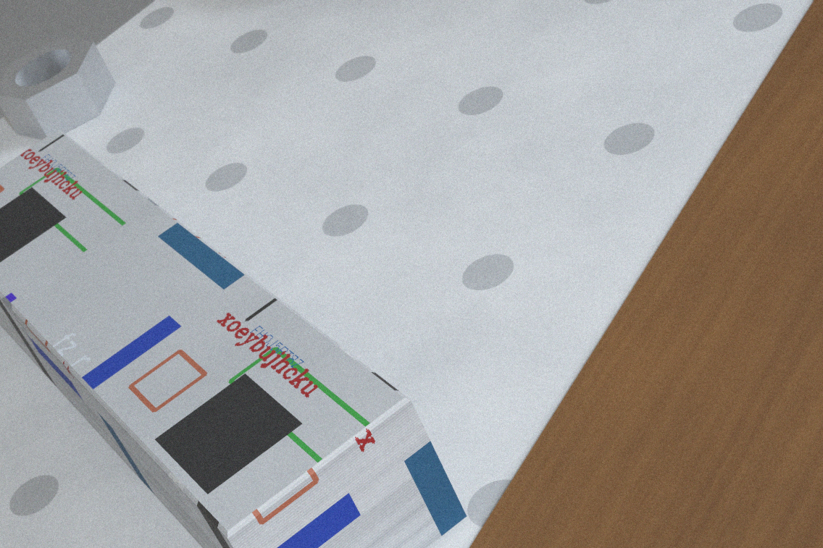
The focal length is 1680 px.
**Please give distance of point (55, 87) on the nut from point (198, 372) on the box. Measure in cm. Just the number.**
20.7

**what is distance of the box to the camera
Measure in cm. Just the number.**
35.7

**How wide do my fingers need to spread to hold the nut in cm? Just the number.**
3.6

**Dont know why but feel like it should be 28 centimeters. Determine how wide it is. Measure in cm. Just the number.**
3.6

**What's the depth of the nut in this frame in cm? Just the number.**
53.8

